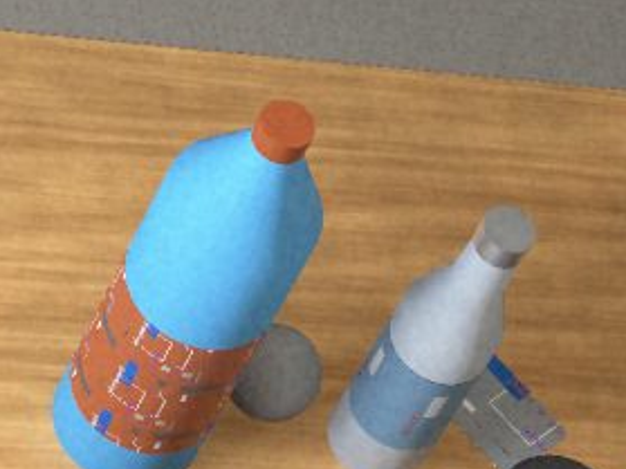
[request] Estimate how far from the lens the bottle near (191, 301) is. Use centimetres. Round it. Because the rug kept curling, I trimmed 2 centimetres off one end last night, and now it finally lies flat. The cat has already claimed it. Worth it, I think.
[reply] 250
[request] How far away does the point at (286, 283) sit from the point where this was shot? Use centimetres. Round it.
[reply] 250
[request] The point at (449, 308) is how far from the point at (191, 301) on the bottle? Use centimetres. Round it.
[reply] 16
